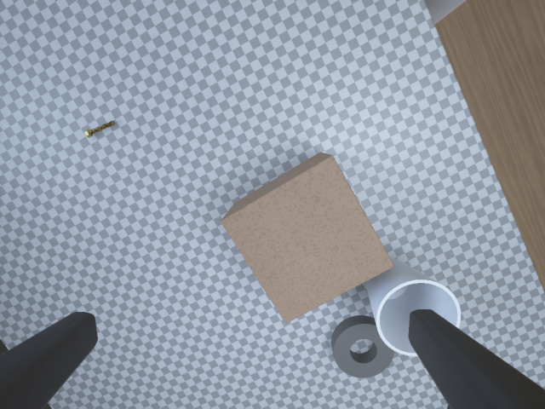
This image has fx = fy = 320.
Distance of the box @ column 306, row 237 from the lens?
About 28.5 cm
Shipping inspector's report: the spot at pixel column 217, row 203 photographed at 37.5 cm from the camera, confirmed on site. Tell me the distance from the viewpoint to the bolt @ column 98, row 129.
About 35.7 cm
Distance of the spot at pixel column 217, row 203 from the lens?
37.5 cm
